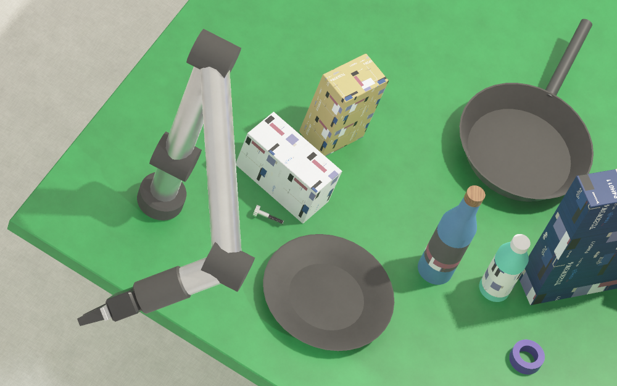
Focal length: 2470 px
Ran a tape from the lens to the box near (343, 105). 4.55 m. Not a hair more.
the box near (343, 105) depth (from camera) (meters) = 4.55
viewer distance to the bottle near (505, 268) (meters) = 4.52
